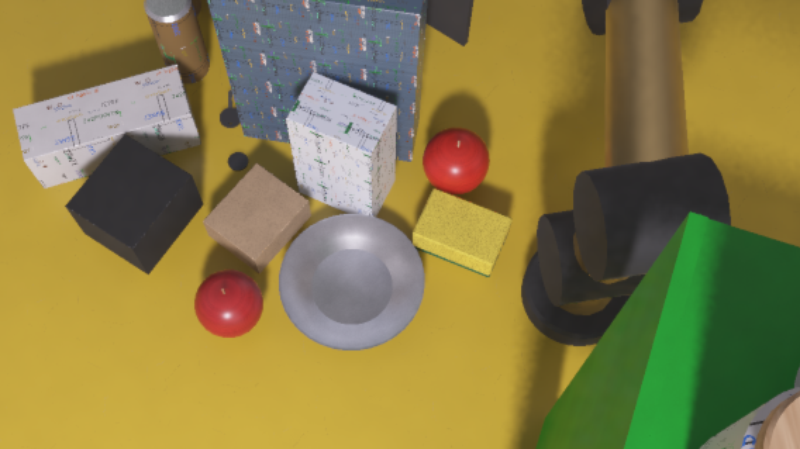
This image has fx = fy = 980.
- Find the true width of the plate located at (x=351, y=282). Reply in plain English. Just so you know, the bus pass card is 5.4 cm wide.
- The true width of the plate located at (x=351, y=282) is 16.2 cm.
